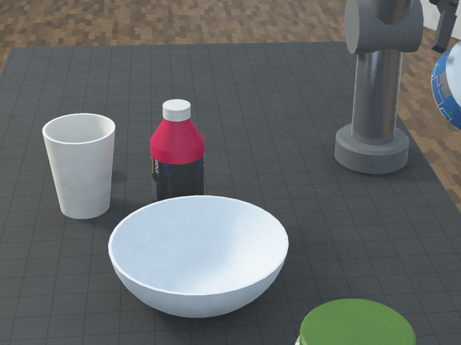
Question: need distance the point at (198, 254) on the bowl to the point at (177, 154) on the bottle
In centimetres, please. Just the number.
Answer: 10.9

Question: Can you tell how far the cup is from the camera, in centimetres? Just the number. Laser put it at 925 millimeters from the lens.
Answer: 92.5

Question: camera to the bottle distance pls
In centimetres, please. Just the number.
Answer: 90.9

